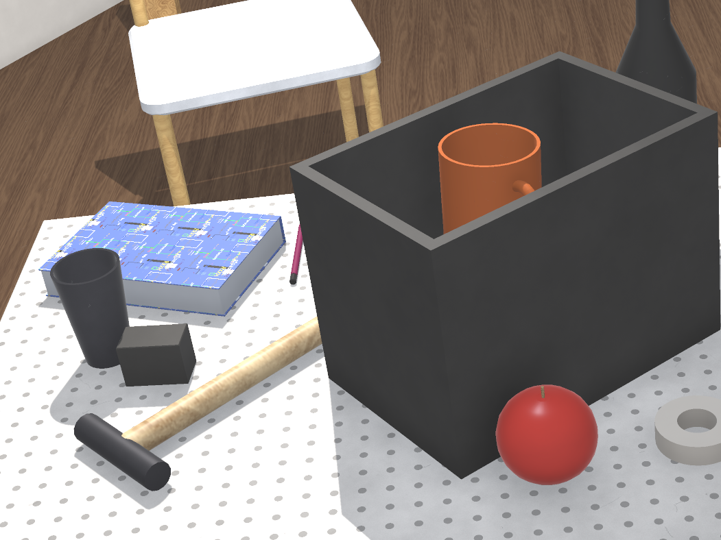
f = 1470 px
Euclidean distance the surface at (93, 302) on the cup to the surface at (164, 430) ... 0.5 feet.
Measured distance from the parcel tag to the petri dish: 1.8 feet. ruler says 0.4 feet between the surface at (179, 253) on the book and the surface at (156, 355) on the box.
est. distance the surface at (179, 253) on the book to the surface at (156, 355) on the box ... 0.4 feet.
